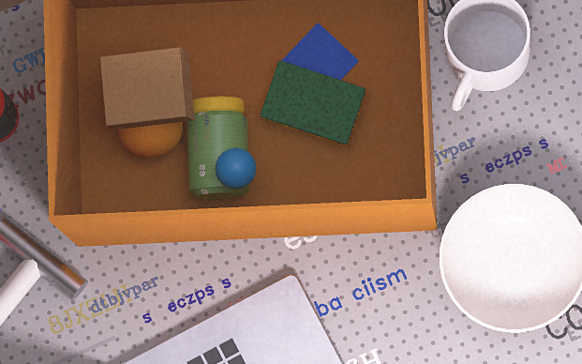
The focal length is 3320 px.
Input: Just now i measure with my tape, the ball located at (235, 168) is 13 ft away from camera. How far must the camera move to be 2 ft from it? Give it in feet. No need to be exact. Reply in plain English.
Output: That comes to 11 ft.
